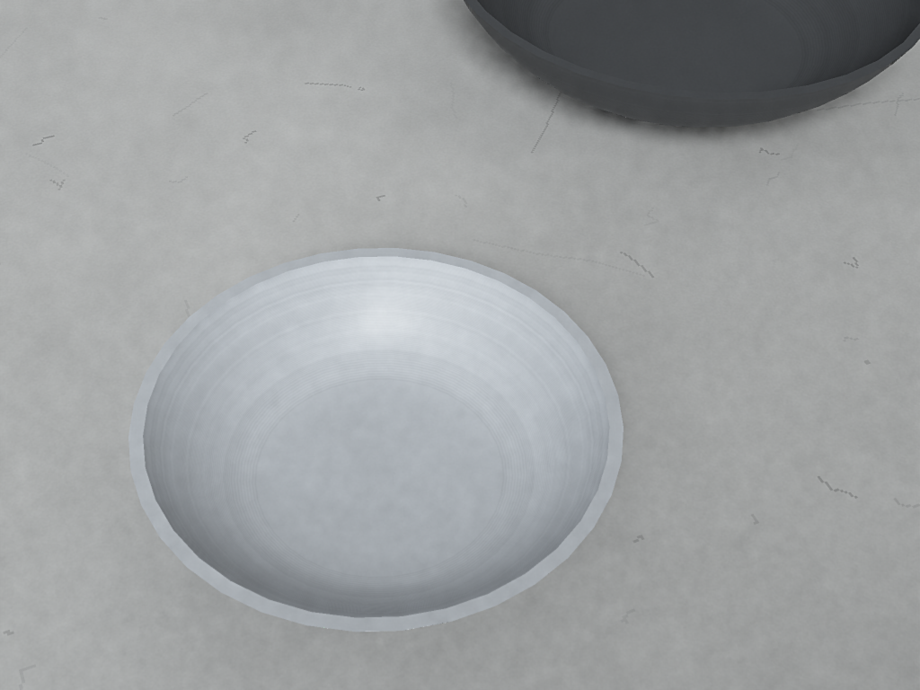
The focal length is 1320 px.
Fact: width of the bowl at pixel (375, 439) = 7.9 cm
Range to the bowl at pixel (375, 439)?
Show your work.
Physical size ≈ 7.9 cm (as stated)
Edge pixels: (128, 439), (622, 439)
Size in the image = 622 − 128 = 494 px
Depth = focal length × physical size / size in the image = 1320 × 7.9 / 494 = 21.1 cm
